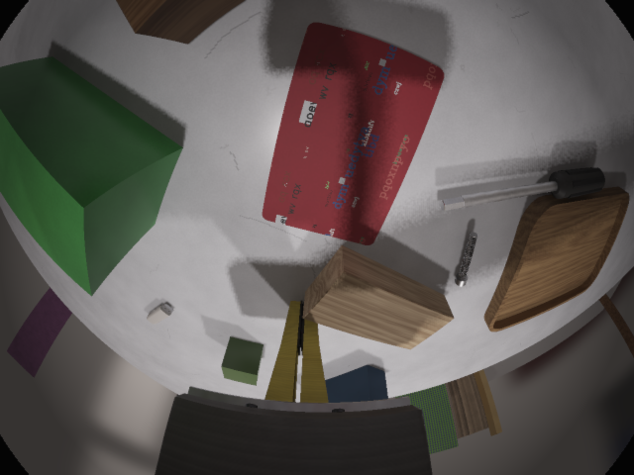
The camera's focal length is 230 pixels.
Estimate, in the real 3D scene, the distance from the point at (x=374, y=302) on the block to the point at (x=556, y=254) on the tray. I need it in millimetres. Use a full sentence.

The straight-line distance between the point at (x=374, y=302) on the block and the point at (x=556, y=254) on the tray is 152mm.

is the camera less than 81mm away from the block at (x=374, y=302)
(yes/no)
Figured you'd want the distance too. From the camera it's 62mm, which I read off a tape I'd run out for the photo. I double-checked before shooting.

yes

